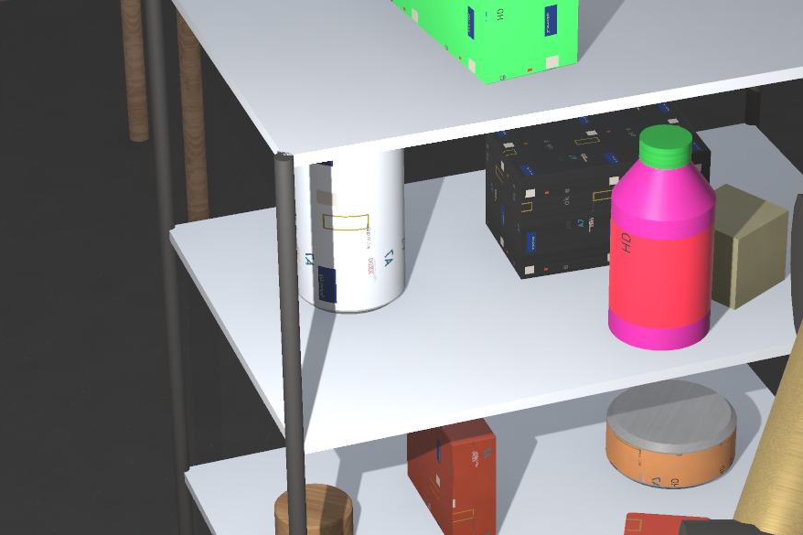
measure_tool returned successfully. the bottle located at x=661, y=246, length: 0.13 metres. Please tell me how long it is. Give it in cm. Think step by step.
Physical span = 13.0 cm (your figure)
Answer: 13.0 cm
